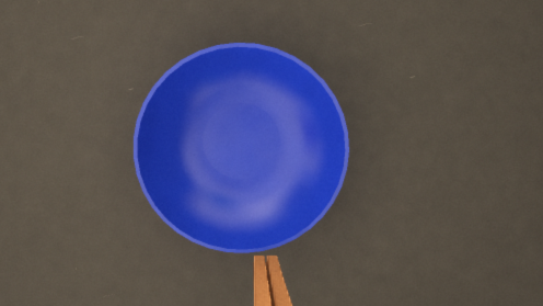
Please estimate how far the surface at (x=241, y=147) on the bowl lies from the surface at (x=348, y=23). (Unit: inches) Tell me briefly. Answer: Estimated: 5.4 inches.
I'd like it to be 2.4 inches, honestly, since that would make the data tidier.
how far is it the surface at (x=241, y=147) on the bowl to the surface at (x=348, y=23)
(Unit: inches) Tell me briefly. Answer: Looks like 5.4 inches.
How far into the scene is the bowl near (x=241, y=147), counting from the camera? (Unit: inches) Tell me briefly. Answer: Around 14.7 inches.
